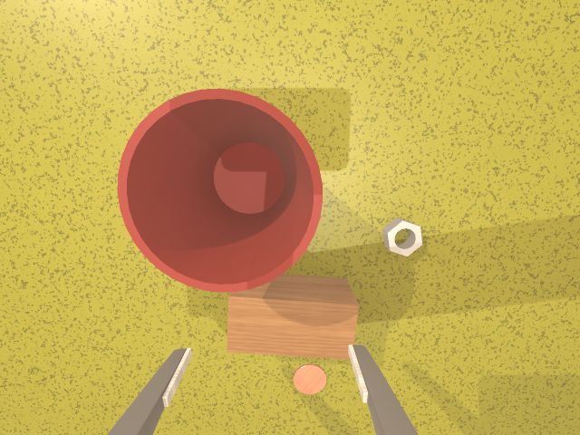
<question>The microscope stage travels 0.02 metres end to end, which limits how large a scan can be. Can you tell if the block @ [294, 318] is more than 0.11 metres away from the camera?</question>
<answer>Yes</answer>
